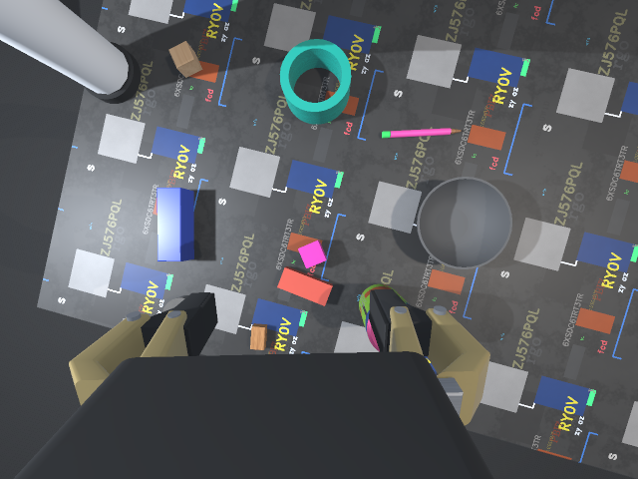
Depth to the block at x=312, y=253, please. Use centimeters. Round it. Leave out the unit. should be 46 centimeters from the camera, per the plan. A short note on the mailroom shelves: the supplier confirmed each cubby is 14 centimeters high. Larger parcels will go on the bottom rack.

43

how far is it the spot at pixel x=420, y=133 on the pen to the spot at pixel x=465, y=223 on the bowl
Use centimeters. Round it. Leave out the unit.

15

